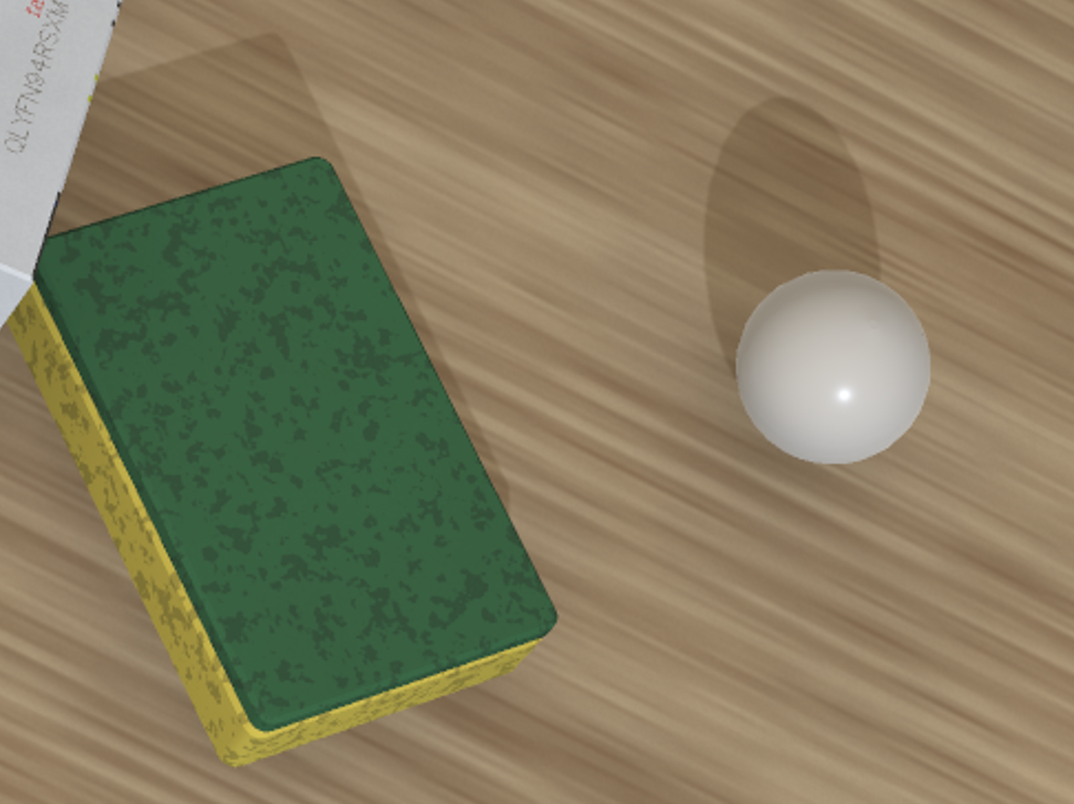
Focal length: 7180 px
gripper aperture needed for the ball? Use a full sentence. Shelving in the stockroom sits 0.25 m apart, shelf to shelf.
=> Measured across, the ball comes to 0.04 m.
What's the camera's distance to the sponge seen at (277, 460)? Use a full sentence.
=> Measured from the camera, the sponge seen at (277, 460) is 1.41 m away.
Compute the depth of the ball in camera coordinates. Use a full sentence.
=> The distance between the lens and the ball is 1.45 m.
